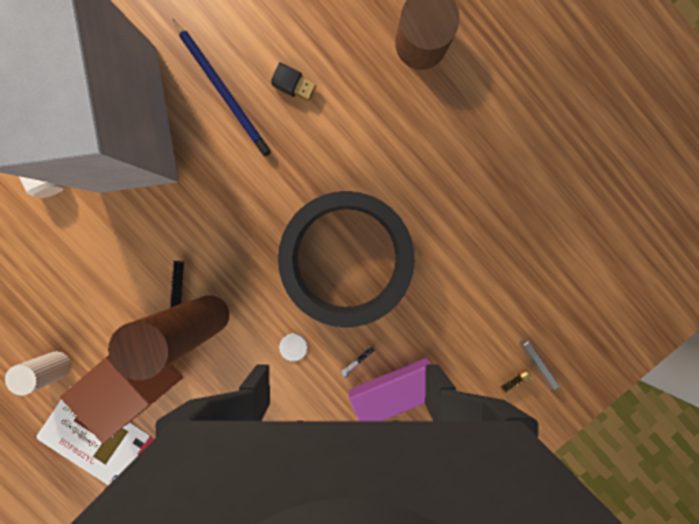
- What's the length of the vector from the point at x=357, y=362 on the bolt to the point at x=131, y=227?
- 20.3 centimeters
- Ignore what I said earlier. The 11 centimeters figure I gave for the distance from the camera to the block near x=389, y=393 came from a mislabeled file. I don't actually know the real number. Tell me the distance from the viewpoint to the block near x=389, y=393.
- 22.8 centimeters
